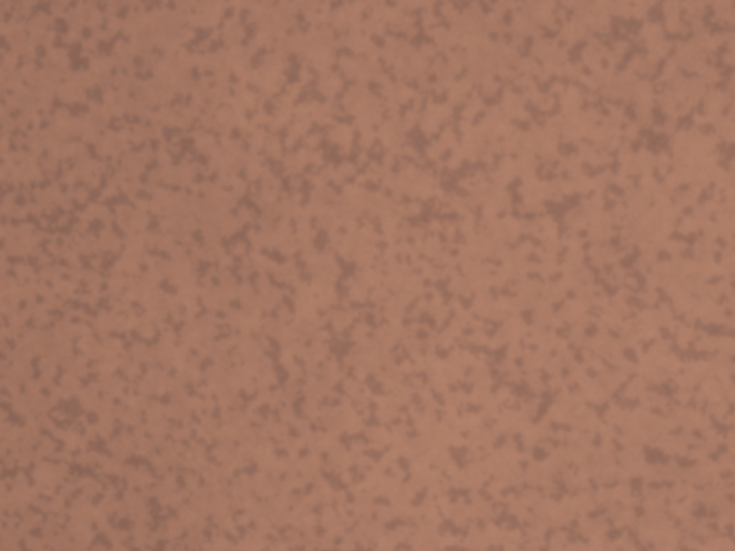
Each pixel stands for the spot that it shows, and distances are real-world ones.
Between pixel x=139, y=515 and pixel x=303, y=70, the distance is 0.03 metres.
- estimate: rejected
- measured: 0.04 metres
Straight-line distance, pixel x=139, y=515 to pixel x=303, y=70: 0.04 metres.
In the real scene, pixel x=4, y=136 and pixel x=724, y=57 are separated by 0.06 metres, point to point.
